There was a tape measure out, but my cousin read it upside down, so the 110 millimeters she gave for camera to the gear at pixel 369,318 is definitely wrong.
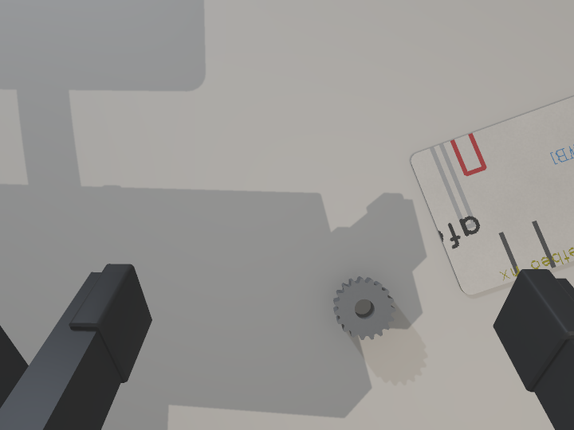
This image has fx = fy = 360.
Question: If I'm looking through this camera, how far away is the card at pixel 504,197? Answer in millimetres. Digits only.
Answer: 129

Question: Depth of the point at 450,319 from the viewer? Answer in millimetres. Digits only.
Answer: 128

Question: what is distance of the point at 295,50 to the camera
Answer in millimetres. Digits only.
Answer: 142

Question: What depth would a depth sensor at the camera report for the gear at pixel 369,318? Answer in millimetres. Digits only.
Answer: 122

